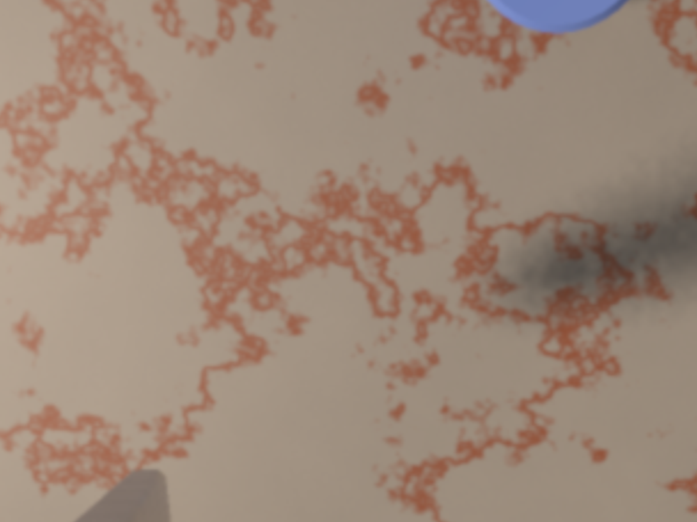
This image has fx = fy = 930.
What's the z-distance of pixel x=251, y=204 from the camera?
Its depth is about 17.7 centimeters.
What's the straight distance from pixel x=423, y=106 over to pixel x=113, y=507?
Approximately 8.5 centimeters.
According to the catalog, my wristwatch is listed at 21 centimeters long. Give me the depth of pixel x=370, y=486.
19.2 centimeters from the camera.
